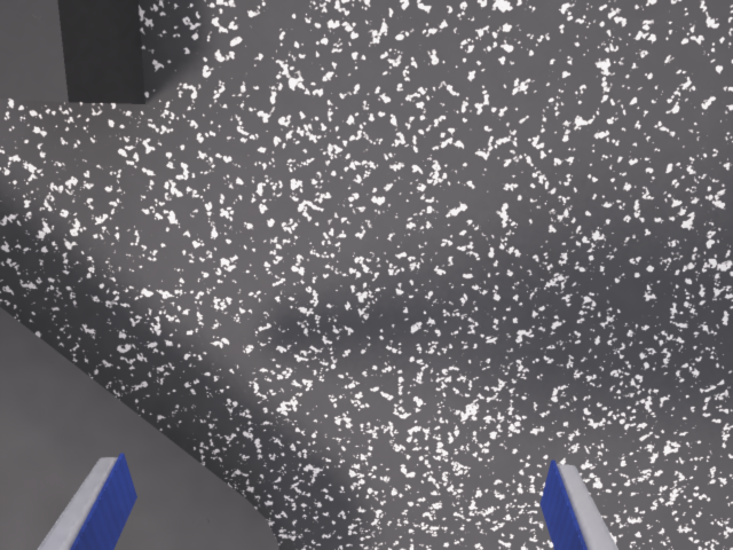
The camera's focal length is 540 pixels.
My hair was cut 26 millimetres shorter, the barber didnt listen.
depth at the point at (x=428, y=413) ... 188 millimetres
